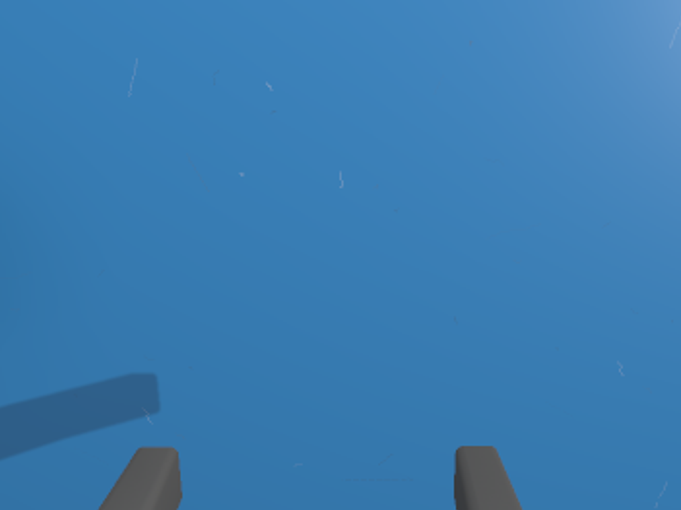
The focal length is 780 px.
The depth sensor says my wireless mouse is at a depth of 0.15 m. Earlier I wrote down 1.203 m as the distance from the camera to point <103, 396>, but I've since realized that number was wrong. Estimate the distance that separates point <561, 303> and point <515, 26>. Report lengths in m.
About 0.088 m
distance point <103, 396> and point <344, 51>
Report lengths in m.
About 0.136 m
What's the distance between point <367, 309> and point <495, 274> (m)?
About 0.043 m
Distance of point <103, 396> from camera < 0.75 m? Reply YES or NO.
YES
